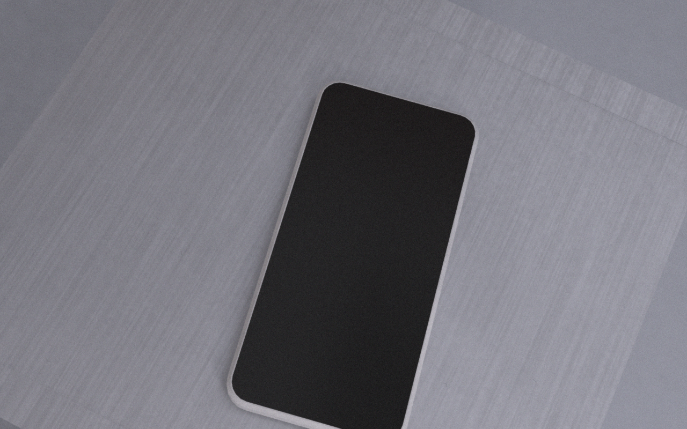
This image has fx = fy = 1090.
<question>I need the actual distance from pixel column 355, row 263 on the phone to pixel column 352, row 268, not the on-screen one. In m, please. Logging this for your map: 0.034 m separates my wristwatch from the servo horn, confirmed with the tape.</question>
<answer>0.003 m</answer>
